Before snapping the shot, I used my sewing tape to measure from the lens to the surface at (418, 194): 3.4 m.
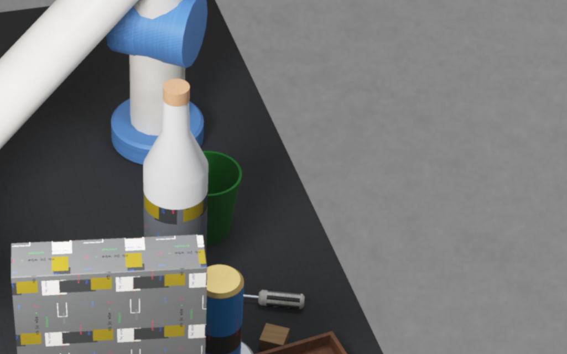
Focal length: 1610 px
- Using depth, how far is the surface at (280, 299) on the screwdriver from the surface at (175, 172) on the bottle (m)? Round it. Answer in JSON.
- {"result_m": 0.2}
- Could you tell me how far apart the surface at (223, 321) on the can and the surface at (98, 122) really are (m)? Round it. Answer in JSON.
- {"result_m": 0.6}
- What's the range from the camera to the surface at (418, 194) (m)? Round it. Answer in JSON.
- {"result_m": 3.4}
